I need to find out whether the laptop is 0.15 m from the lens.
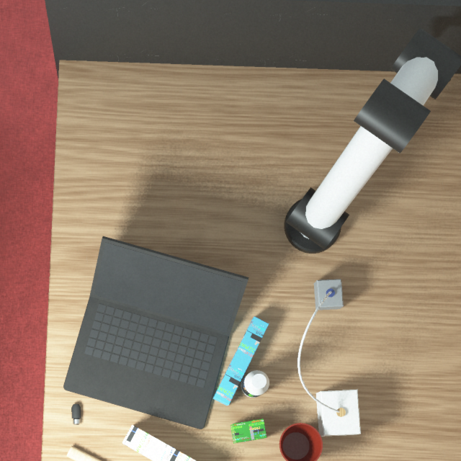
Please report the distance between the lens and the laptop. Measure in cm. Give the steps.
Actual size ≈ 31.0 cm
Edges: (84, 313), (224, 353)
Size in the image = √((224 - 84)² + (353 - 313)²) = 146 px
Focal length ≈ 1480 px
Distance from the camera = focal length · actual size / size in the image = 1480 · 31.0 / 146 = 314.2 cm
